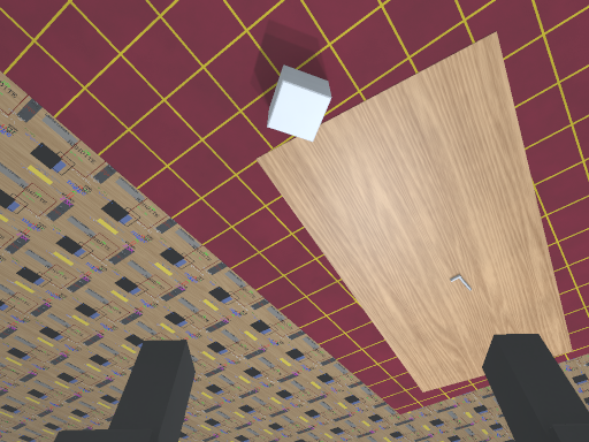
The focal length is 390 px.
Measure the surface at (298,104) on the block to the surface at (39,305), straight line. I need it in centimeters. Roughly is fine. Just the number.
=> 163
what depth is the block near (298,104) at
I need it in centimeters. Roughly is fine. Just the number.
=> 32
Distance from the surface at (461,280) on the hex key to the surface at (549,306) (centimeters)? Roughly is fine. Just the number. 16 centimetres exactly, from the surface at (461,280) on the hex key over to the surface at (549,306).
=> 16
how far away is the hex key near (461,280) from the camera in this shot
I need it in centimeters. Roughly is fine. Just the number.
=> 54
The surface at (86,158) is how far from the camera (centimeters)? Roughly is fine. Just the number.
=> 123
